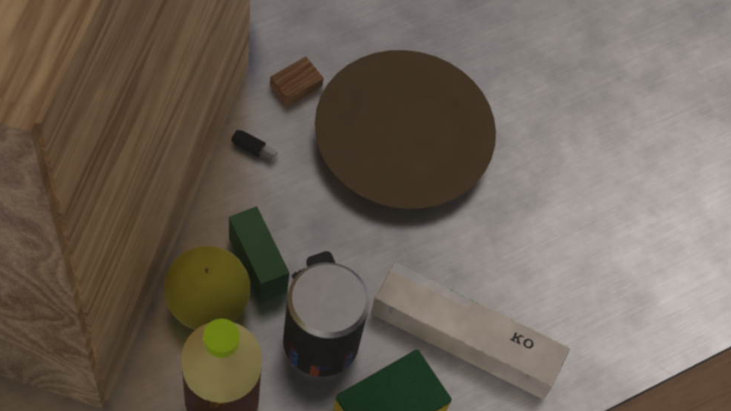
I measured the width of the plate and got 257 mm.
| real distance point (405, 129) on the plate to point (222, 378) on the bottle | 549 mm |
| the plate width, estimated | 257 mm |
